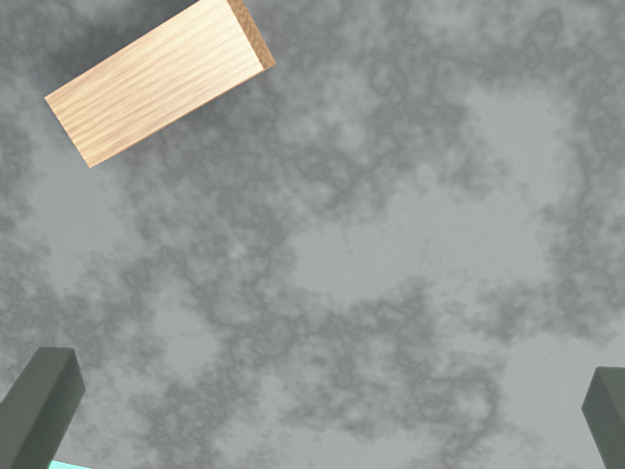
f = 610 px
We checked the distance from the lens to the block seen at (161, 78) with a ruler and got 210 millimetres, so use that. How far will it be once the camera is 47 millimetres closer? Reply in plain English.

That would be 163 millimetres.

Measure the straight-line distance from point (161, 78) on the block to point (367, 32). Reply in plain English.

It comes to 76 millimetres.

